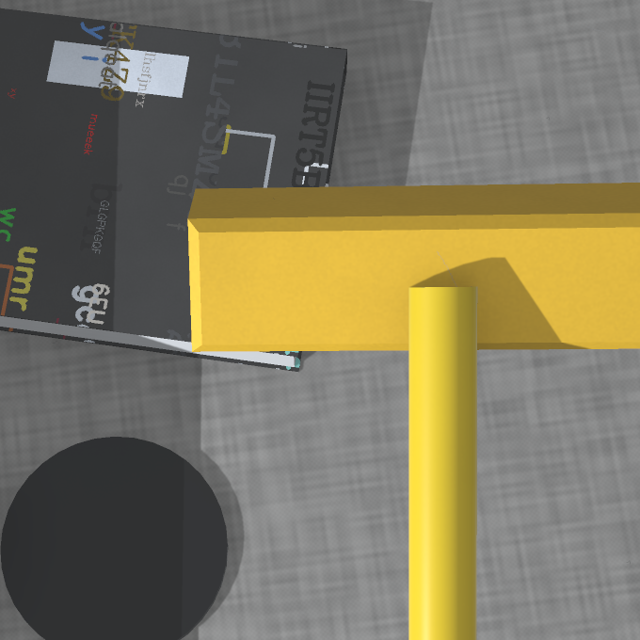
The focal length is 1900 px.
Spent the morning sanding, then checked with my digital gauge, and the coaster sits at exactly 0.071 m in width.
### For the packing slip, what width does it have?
0.071 m

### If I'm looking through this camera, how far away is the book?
It's 0.616 m away.

